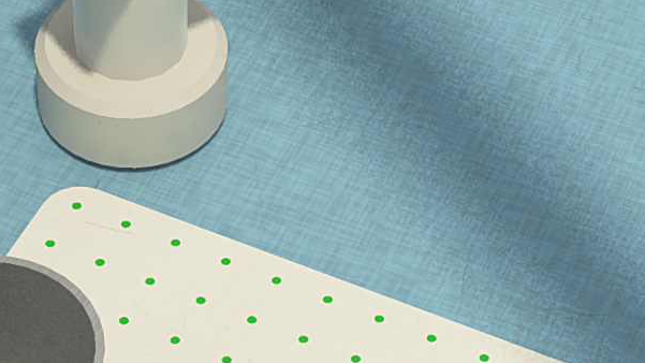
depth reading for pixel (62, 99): 1094 millimetres
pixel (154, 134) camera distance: 1096 millimetres
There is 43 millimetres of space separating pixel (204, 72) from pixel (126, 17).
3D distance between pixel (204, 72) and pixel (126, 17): 43 millimetres
